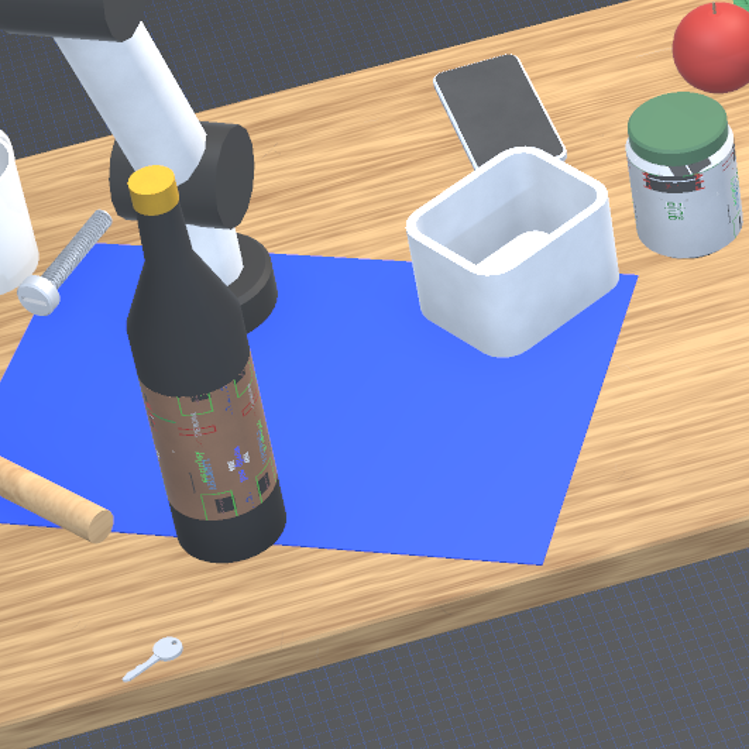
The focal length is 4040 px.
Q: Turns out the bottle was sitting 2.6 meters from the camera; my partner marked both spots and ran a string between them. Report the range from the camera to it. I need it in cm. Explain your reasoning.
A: Depth = 260.0 cm (given)
No estimate is needed, so the answer is 260.0 cm.
